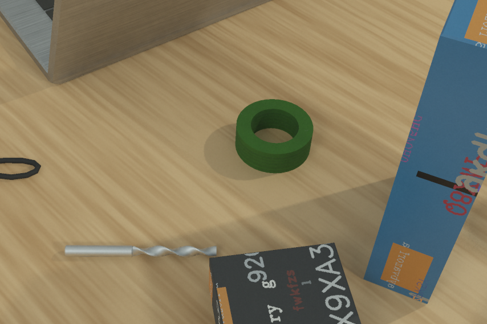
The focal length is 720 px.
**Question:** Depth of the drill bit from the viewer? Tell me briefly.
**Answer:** That's 42.4 cm.

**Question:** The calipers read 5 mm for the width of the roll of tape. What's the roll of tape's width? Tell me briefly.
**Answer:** I think there's been a mix-up: it looks like 5 cm, not 5 mm.

